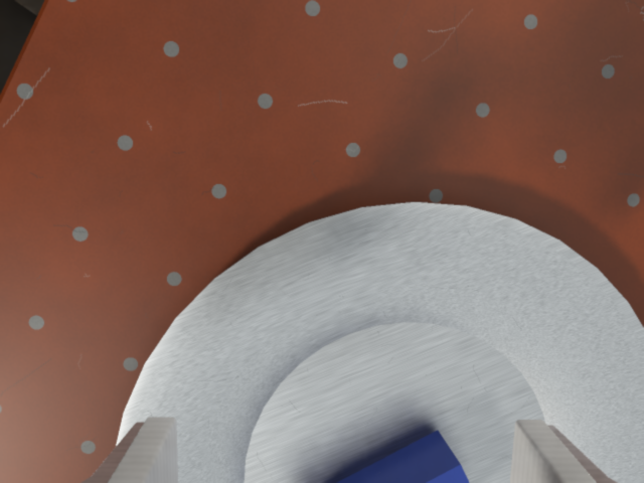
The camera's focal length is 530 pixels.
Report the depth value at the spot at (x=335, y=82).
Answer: Somewhere near 18.7 cm.
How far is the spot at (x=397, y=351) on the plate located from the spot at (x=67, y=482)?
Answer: Around 13.2 cm, point to point.
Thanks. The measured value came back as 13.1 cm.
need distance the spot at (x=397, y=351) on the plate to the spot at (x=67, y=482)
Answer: From what you told me, 13.1 cm.
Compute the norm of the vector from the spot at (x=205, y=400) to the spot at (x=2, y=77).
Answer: I get 82.6 cm.
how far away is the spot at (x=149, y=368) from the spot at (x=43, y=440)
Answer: It comes to 5.4 cm.
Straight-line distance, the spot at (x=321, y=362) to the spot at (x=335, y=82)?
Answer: I get 10.1 cm.
